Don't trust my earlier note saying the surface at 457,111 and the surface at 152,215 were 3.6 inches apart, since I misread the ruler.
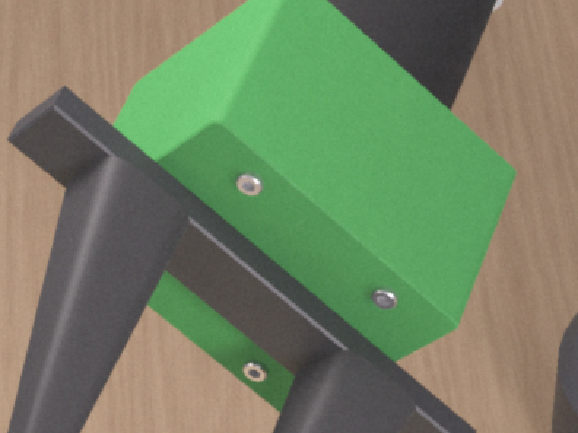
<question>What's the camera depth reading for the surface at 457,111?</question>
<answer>33.4 inches.</answer>
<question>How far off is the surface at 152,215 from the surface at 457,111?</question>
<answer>16 inches.</answer>
